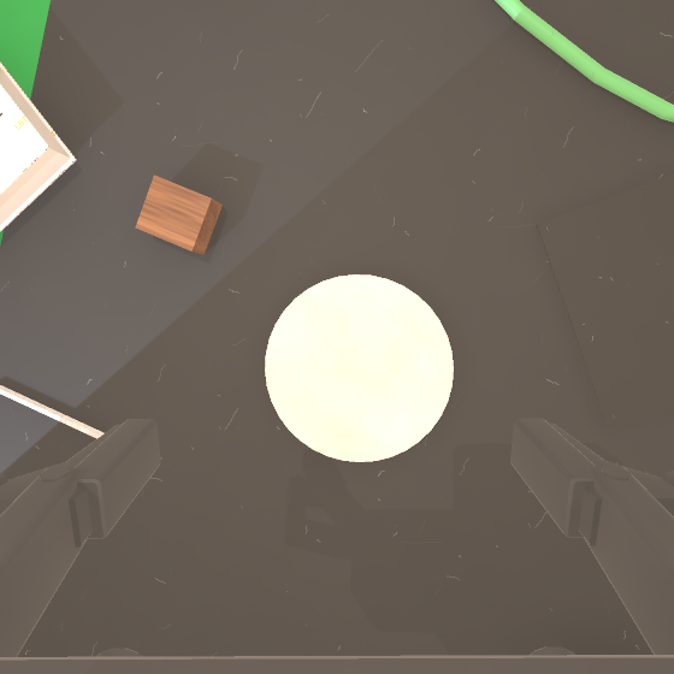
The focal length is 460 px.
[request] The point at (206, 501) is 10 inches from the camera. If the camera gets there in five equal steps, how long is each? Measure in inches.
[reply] That comes to 2 inches.
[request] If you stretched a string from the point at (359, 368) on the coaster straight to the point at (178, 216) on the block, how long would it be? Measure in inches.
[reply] 4.6 inches
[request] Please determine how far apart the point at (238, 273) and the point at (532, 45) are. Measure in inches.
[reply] I get 7.1 inches.
